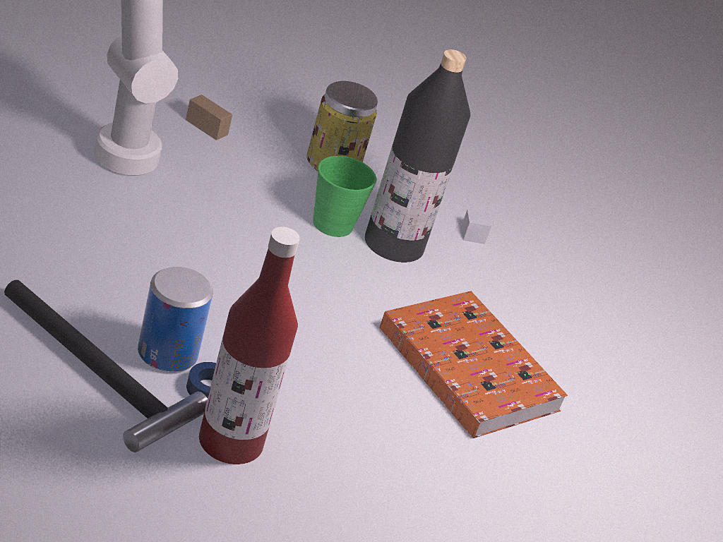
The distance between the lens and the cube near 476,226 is 2.06 m.
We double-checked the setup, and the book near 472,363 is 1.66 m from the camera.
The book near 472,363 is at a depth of 1.66 m.
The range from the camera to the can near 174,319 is 1.51 m.
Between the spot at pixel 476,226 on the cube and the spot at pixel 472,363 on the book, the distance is 0.28 m.
